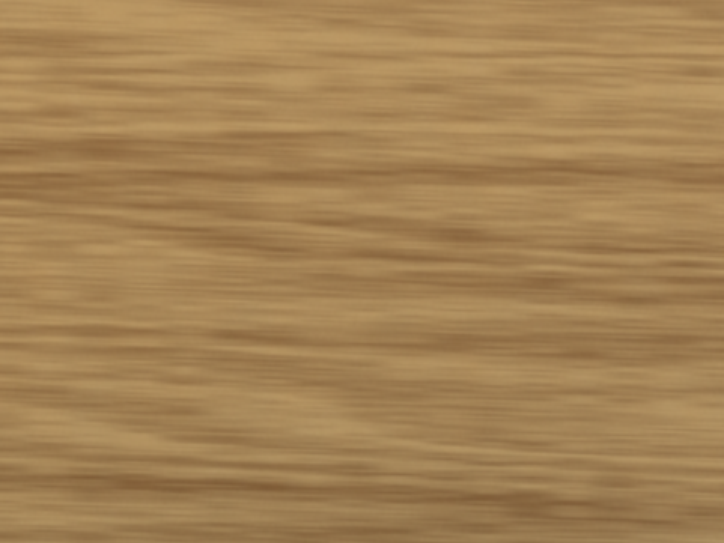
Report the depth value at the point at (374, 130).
1.24 m

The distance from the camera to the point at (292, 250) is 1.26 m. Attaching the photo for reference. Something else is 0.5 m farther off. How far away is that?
1.76 m

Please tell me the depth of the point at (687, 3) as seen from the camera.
1.24 m

